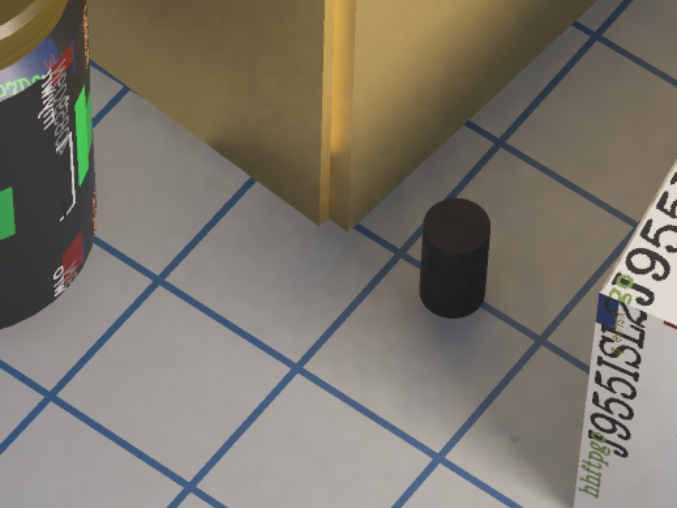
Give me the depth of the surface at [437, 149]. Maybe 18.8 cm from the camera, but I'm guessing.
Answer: Around 110.6 cm.
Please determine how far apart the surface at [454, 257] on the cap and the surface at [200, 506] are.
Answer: Roughly 8.5 cm.
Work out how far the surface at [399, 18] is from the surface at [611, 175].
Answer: 9 cm
